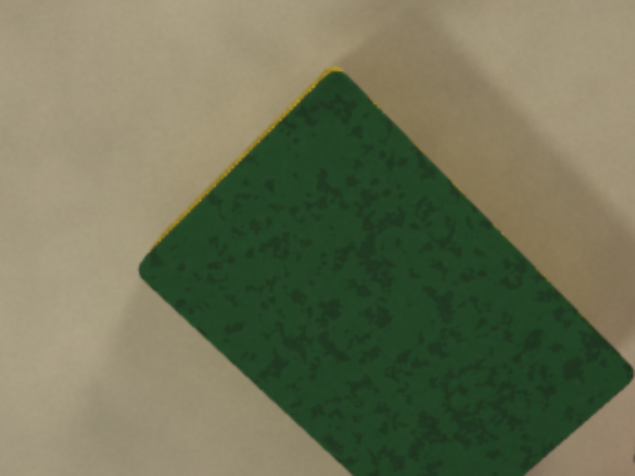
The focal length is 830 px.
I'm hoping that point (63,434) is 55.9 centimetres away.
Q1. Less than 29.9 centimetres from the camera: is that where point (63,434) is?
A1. yes

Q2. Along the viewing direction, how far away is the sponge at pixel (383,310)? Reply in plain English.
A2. 19.9 centimetres.

